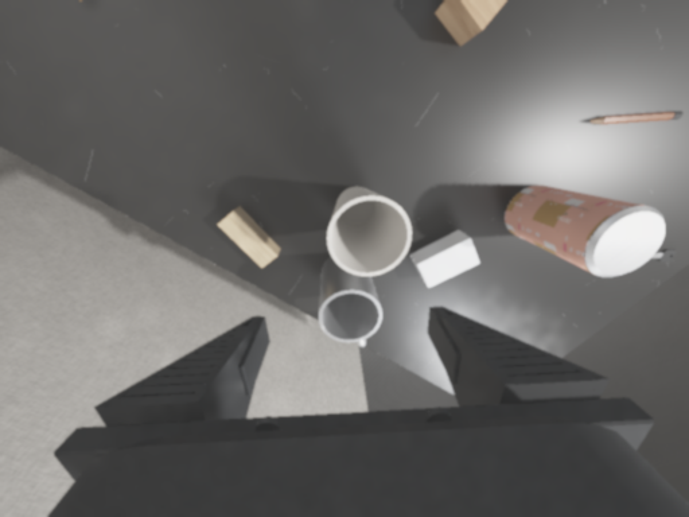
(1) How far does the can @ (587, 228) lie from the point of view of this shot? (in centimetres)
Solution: 22.5 centimetres.
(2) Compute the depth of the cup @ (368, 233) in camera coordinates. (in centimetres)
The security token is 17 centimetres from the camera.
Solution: 29.4 centimetres.
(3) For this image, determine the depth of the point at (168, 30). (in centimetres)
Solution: 23.9 centimetres.
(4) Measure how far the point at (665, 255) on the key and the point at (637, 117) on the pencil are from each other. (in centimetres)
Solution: 21.8 centimetres.
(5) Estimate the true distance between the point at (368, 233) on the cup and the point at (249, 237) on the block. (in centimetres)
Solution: 13.9 centimetres.
